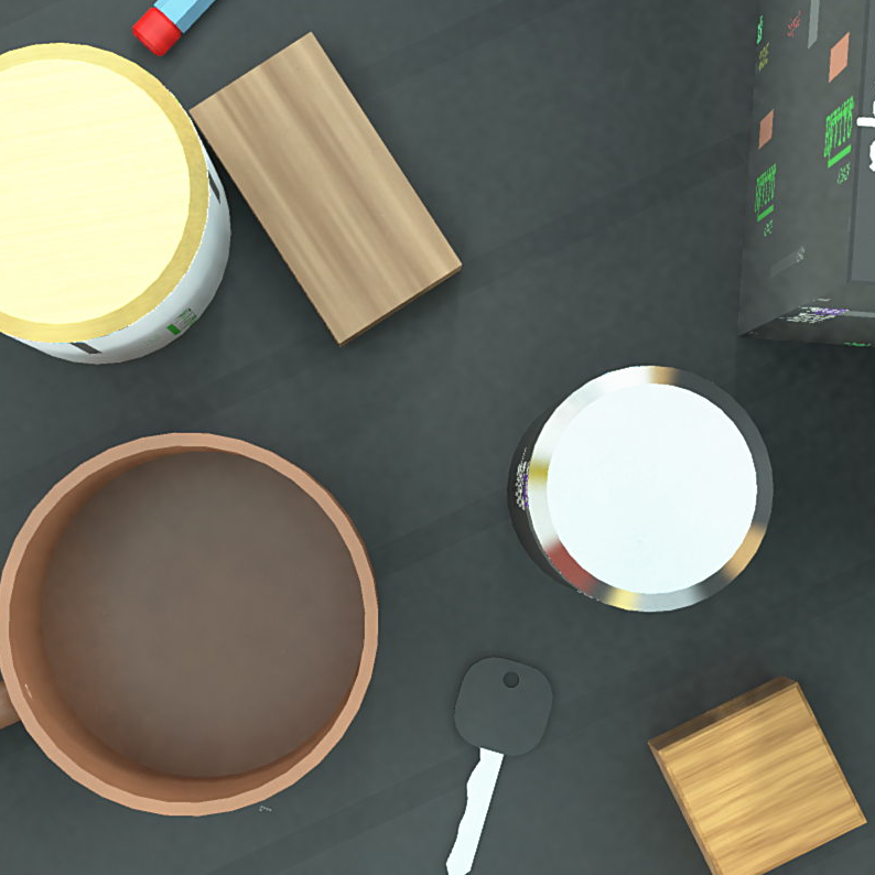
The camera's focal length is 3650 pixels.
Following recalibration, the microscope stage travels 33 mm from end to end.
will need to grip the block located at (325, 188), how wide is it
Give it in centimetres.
Roughly 3.6 centimetres.
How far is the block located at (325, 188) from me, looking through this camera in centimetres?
Roughly 89.7 centimetres.
